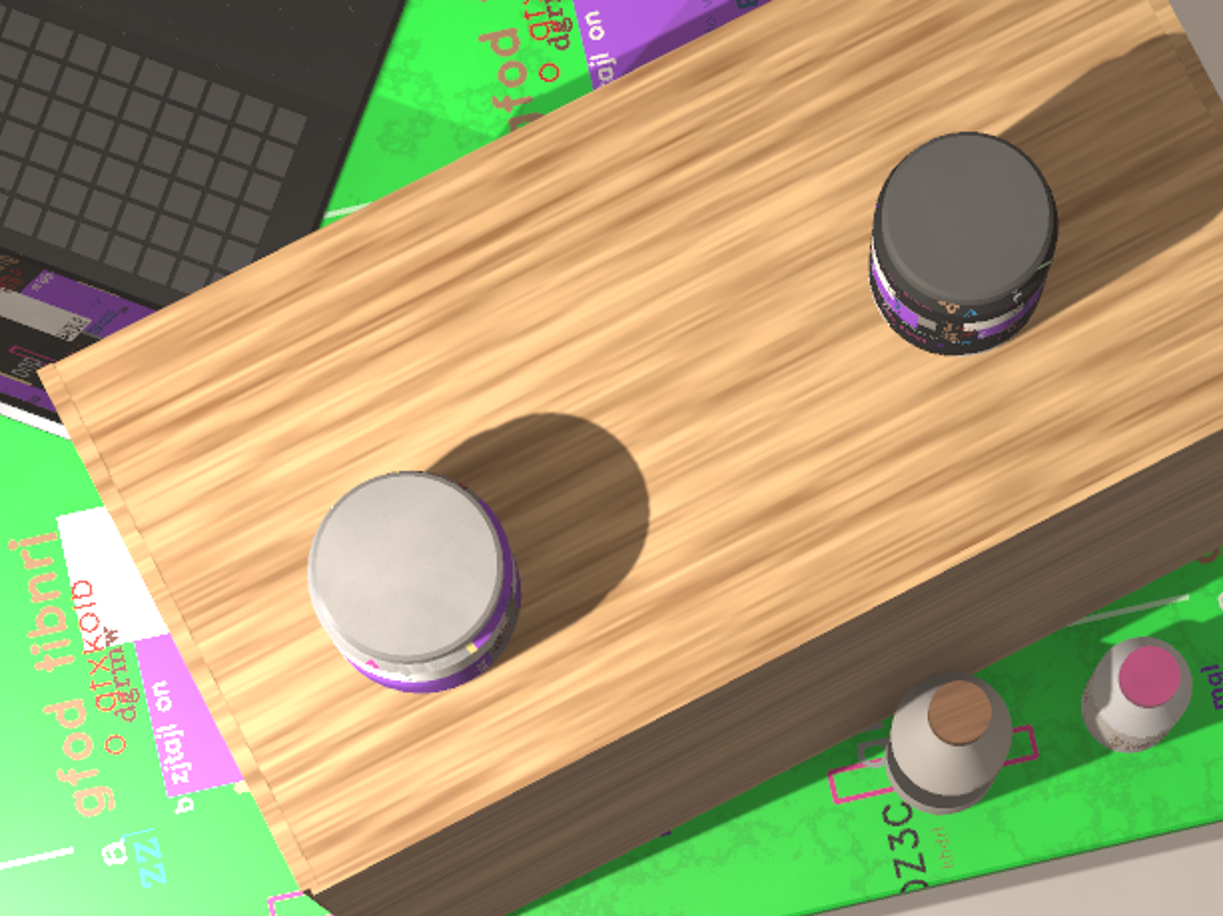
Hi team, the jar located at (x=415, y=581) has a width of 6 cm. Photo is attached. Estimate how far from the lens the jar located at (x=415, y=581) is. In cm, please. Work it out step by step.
Actual size = 6.0 cm (given)
Edge pixels: (332, 637), (500, 525)
Apparent size = √((500 − 332)² + (637 − 525)²) = 202 px
Focal length ≈ 4830 px
Distance = focal length × actual size ÷ apparent size = 4830 × 6.0 ÷ 202 = 143.5 cm
